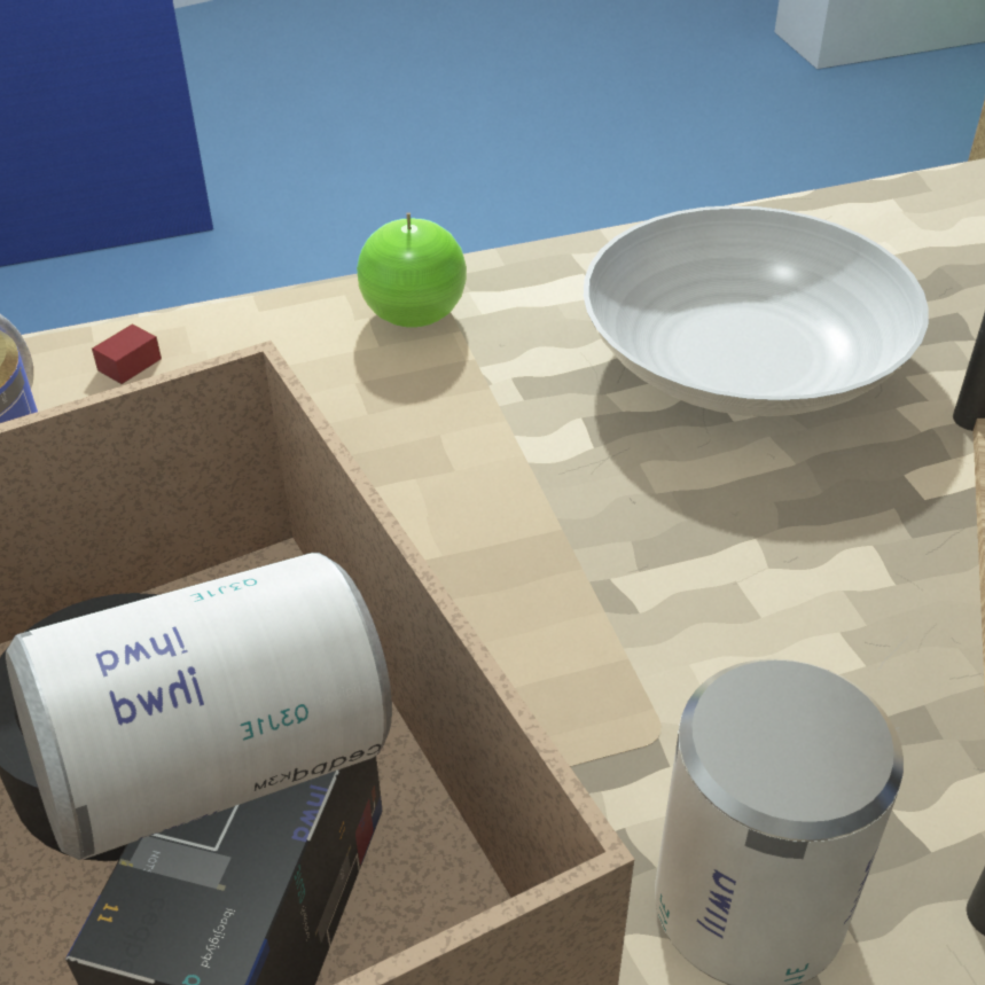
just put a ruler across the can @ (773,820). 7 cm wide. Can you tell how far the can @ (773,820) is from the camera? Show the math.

True size ≈ 7.0 cm (given)
Edge pixels: (669, 791), (873, 858)
Apparent size = √((873 - 669)² + (858 - 791)²) = 215 px
Focal length ≈ 1290 px
Depth = focal length × true size / apparent size = 1290 × 7.0 / 215 = 42.0 cm
